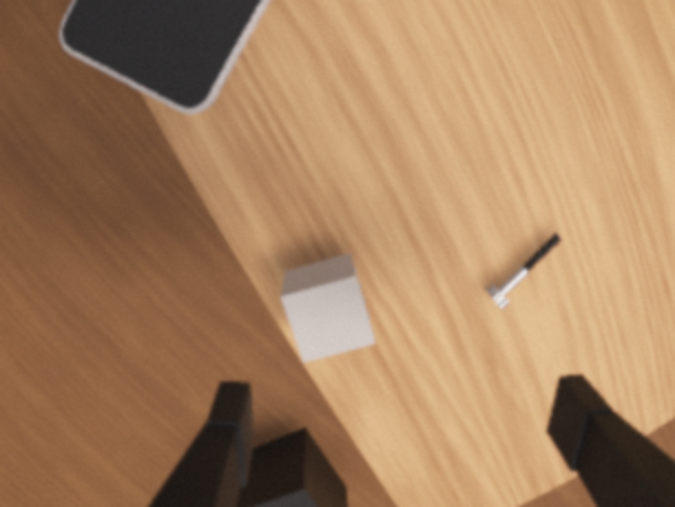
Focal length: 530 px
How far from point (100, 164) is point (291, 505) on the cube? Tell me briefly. I'd say 16.1 cm.
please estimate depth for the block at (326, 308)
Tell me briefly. Estimated at 19 cm.
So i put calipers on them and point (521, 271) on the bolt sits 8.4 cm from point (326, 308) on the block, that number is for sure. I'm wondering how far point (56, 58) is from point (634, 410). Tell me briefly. It comes to 32.8 cm.
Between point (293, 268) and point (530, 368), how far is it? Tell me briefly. I get 12.1 cm.
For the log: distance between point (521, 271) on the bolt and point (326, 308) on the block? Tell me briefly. It's 8.4 cm.
